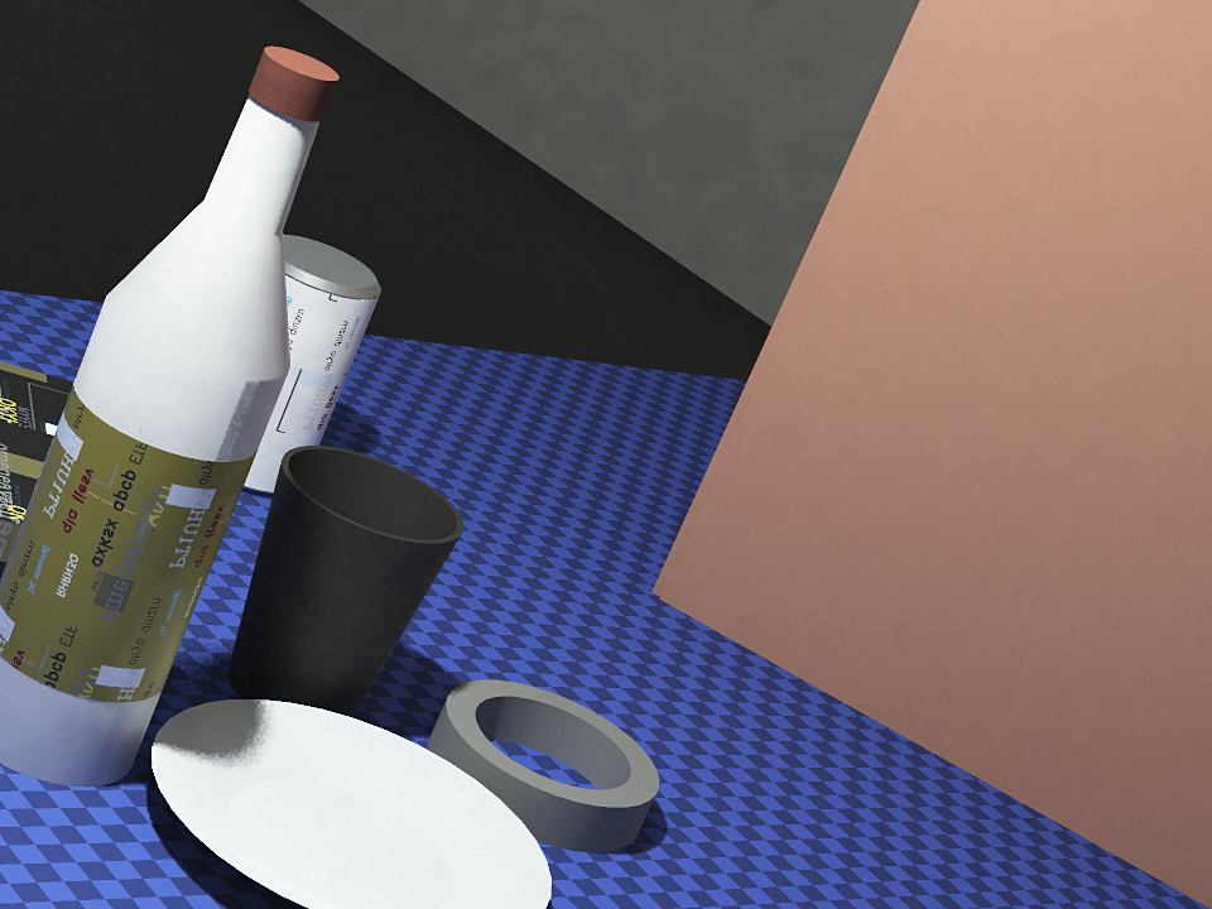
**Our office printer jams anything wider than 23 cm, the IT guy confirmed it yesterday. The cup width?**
Approx. 7.4 cm.

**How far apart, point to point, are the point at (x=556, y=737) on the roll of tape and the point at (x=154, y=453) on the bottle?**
Approx. 32.1 cm.

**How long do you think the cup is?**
Approx. 11.6 cm.

